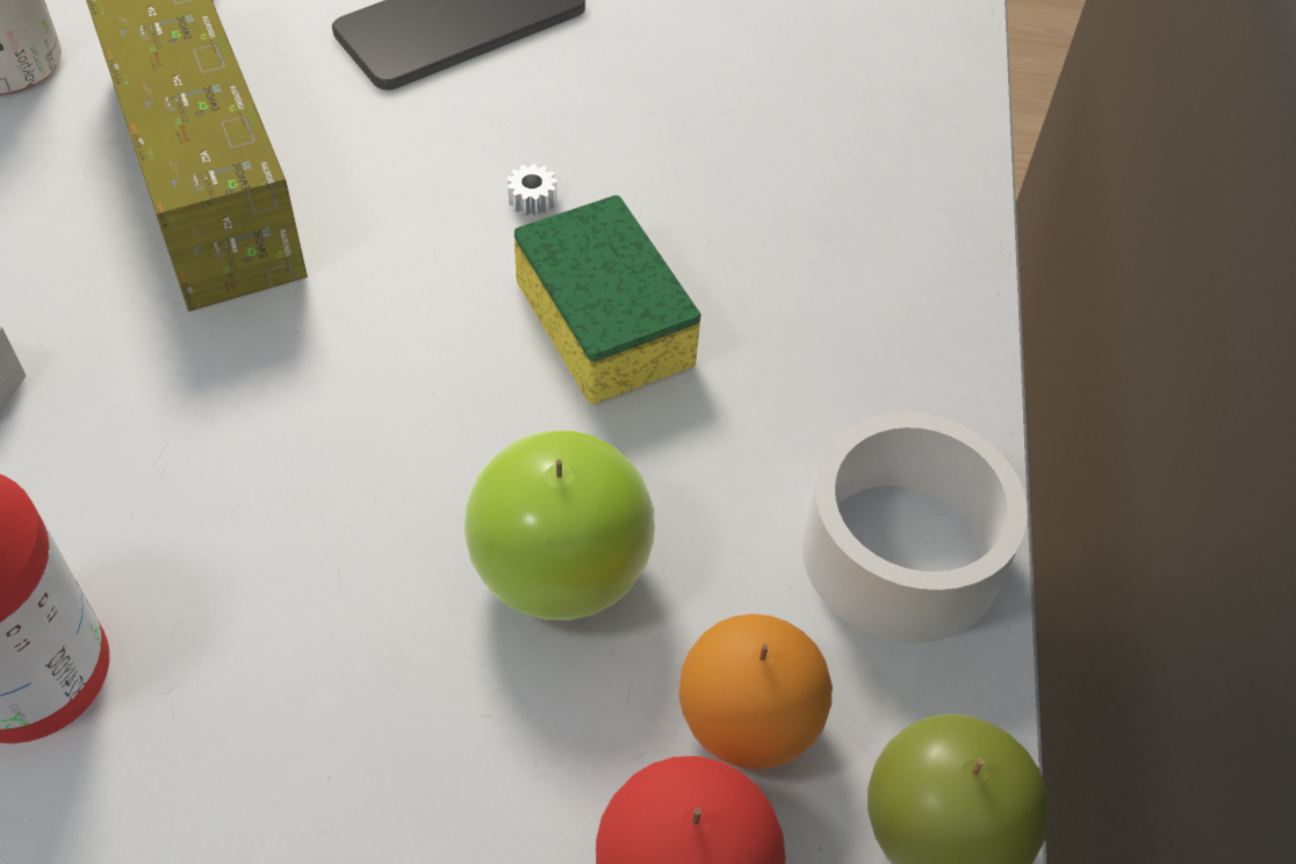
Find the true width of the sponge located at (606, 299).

about 6.9 centimetres

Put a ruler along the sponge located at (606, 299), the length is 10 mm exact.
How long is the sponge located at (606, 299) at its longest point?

That 10 mm doesn't fit this picture. I'd estimate 10.2 centimetres.

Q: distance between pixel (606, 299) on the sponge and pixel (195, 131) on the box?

about 22.7 centimetres

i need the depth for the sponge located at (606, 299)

about 70.5 centimetres

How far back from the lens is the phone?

about 88.5 centimetres

